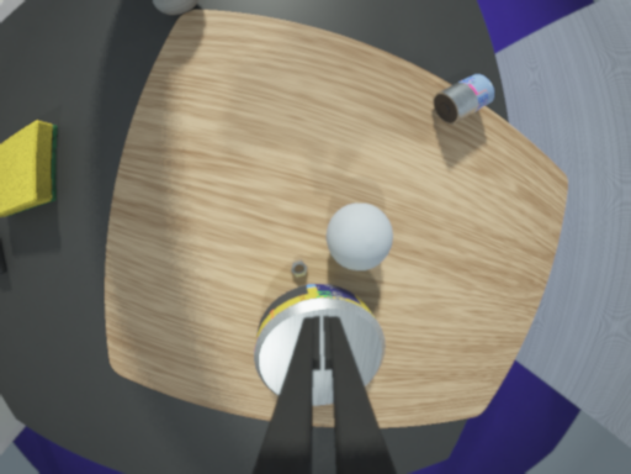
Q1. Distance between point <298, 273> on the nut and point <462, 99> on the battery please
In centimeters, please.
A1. Roughly 16.6 cm

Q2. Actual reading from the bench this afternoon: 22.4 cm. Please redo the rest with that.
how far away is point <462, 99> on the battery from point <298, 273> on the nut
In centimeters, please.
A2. 22.4 cm

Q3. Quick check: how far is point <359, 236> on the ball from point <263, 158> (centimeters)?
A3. Roughly 10.6 cm

